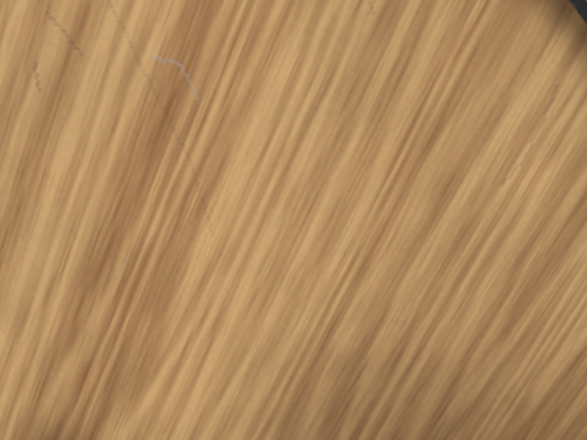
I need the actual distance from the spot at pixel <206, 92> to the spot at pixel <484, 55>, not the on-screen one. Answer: 4.2cm
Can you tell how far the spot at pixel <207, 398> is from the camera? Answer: 11.8cm
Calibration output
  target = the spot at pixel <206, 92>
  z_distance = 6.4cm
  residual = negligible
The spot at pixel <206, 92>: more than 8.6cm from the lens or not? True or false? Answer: false
